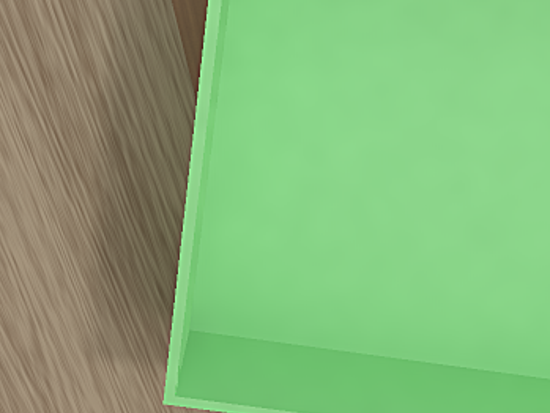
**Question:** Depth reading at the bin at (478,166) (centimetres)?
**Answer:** Around 34.7cm

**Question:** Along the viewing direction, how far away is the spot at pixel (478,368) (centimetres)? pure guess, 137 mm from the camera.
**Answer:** Around 37.8cm

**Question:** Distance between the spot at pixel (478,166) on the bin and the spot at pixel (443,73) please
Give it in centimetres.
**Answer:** Around 4.5cm

